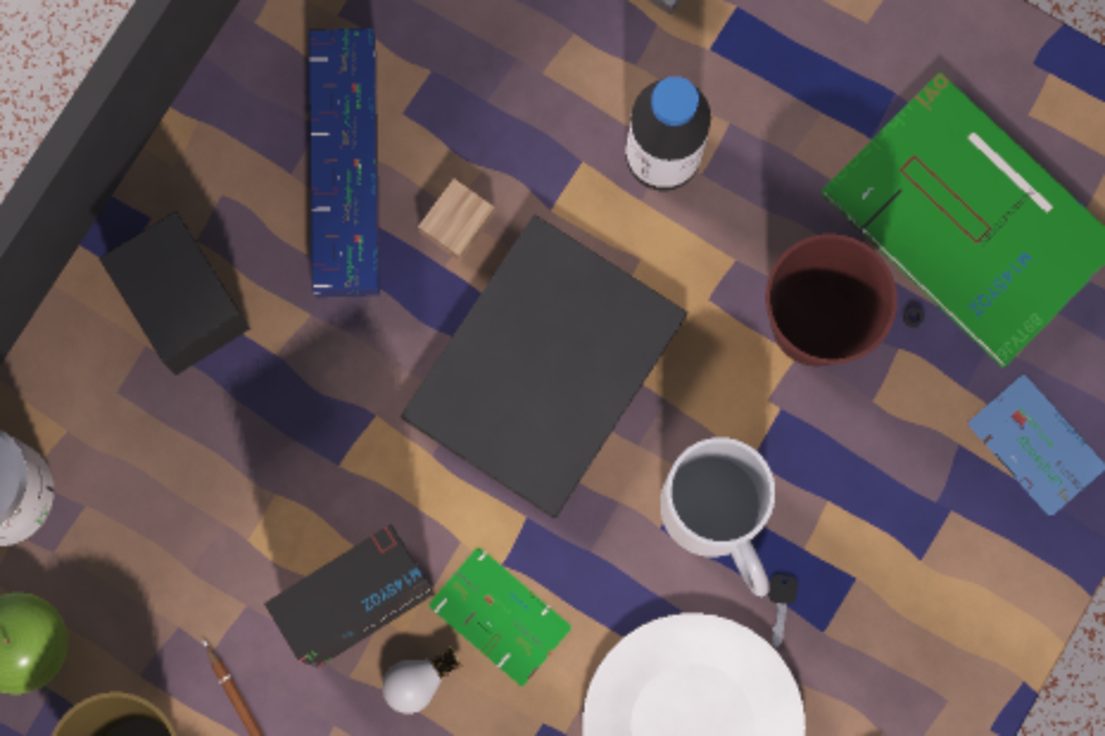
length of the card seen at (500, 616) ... 0.08 m
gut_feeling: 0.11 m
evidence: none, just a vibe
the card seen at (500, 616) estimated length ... 0.08 m
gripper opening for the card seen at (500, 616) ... 0.05 m
